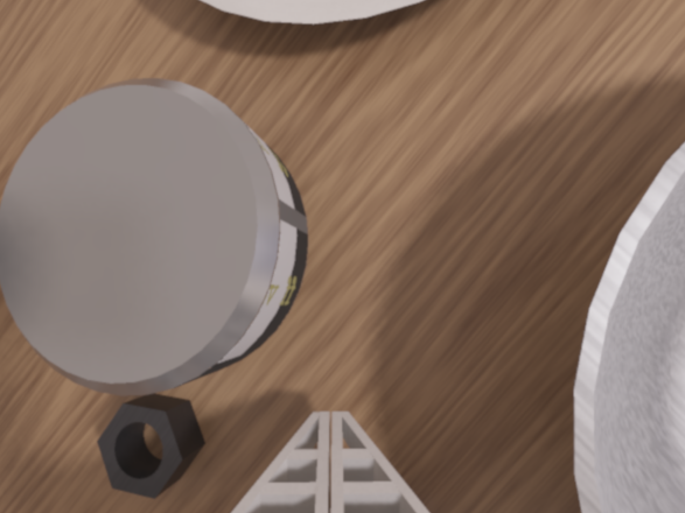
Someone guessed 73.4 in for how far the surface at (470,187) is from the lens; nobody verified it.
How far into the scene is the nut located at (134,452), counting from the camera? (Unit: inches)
5
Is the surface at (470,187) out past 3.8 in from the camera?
Yes
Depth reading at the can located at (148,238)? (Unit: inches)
3.9
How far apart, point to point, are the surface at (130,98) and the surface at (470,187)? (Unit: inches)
3.8
